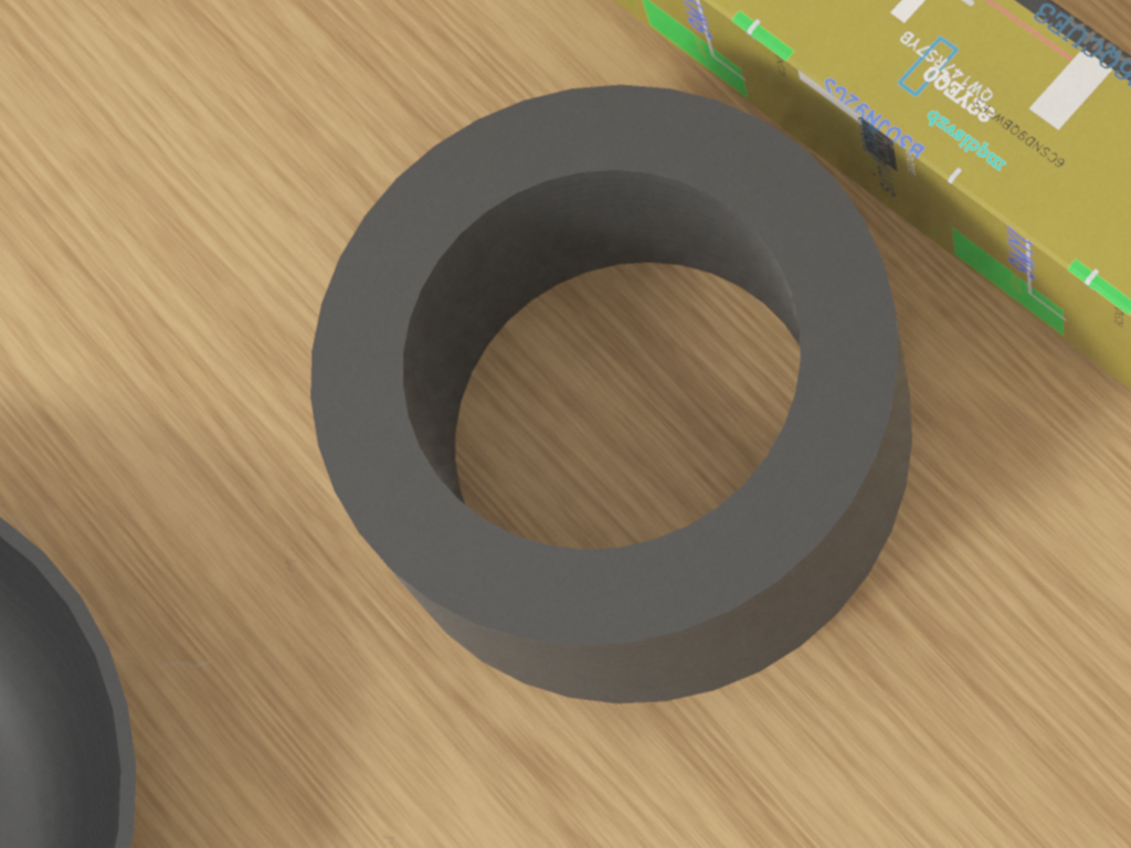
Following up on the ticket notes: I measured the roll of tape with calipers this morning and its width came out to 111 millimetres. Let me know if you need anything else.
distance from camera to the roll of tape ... 552 millimetres
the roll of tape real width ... 111 millimetres
